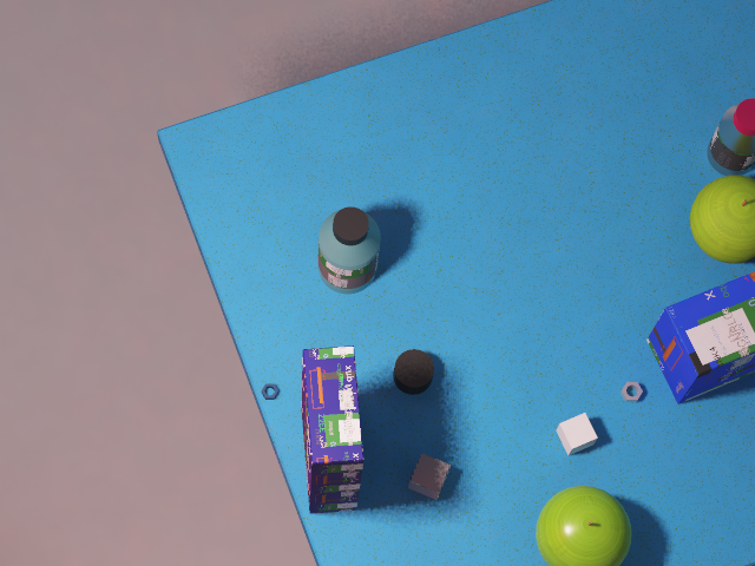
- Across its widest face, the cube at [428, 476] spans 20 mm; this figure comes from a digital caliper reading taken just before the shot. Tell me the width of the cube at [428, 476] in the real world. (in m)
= 0.02
